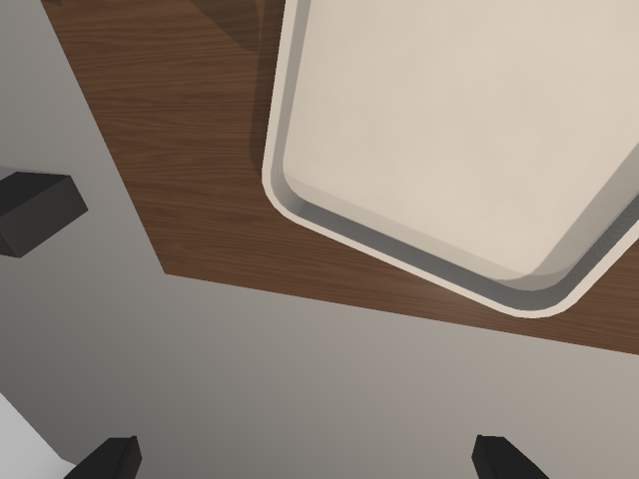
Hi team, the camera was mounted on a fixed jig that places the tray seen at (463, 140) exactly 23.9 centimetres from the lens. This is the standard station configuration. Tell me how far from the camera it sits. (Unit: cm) 23.9 centimetres.
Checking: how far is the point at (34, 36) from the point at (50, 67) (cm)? 8.9 centimetres.
